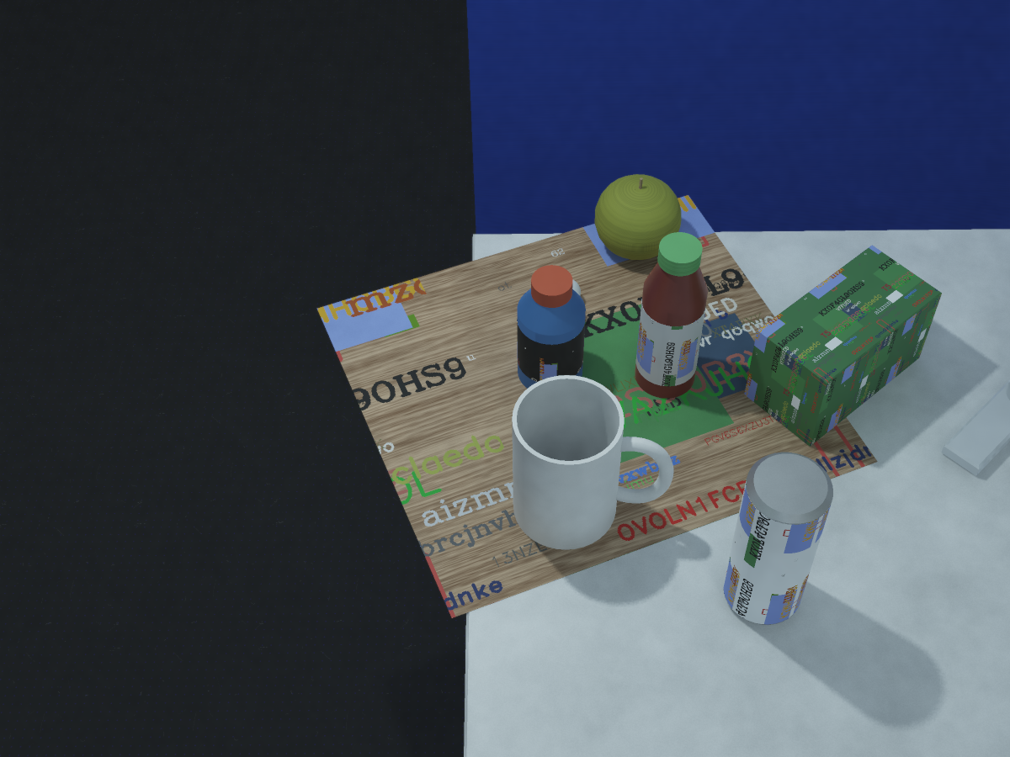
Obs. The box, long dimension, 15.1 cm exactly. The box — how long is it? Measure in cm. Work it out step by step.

Real span: about 15.1 cm (as stated)
No estimate is needed, so the answer is 15.1 cm.
